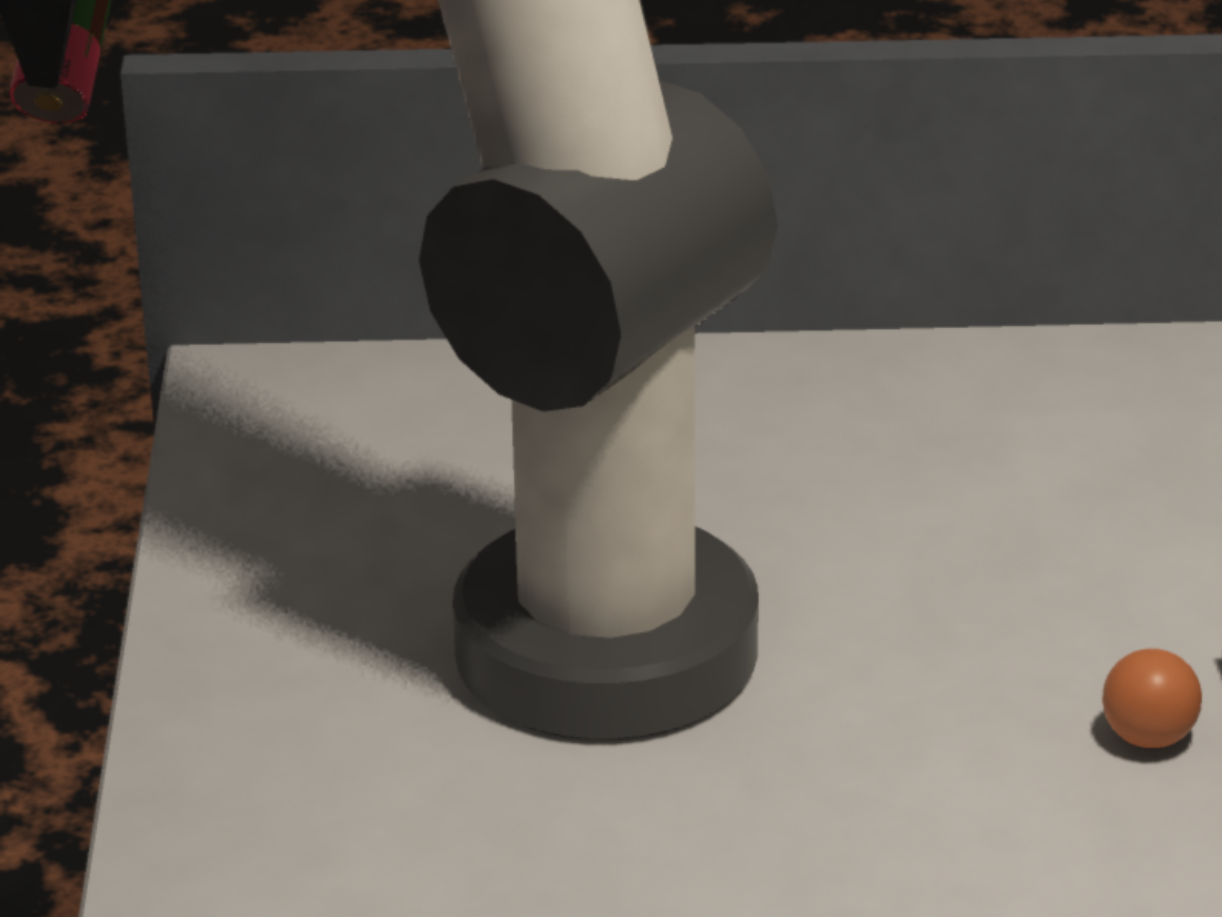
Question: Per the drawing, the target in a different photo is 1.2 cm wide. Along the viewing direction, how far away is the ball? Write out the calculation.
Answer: Real size ≈ 3.9 cm
Endpoints: (1117, 663), (1188, 733)
Size in pixels = sqrt((1188 - 1117)^2 + (733 - 663)^2) = 100 px
Focal length ≈ 3620 px
Depth = focal length * real size / size in pixels = 3620 * 3.9 / 100 = 141.2 cm
